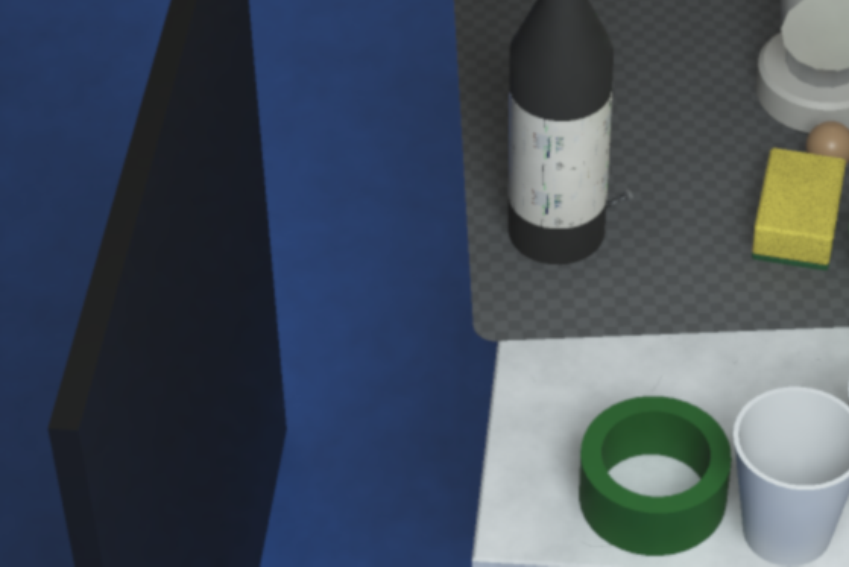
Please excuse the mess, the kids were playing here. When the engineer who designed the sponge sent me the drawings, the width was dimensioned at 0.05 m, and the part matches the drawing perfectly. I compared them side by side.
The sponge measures 0.05 m across.
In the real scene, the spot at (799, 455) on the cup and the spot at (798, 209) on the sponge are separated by 0.21 m, point to point.
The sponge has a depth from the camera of 1.62 m.
